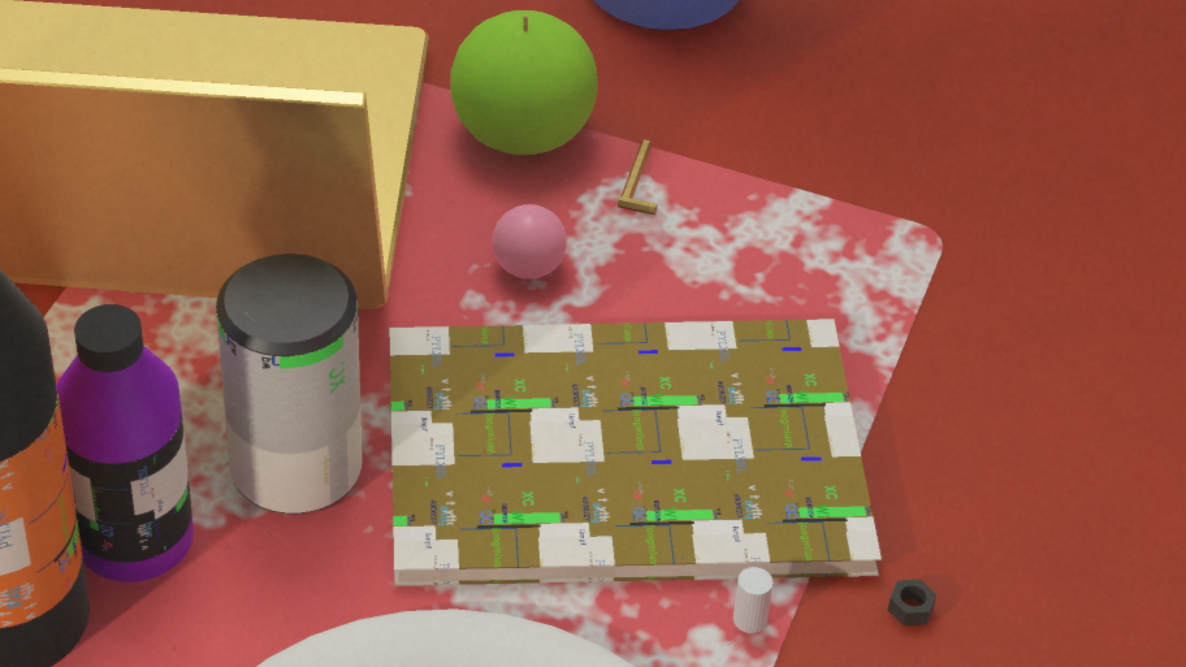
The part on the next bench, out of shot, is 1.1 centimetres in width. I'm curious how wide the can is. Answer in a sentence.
I'd estimate 6.4 centimetres.
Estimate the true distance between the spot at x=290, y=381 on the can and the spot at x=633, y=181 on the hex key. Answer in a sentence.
The distance is about 31 centimetres.
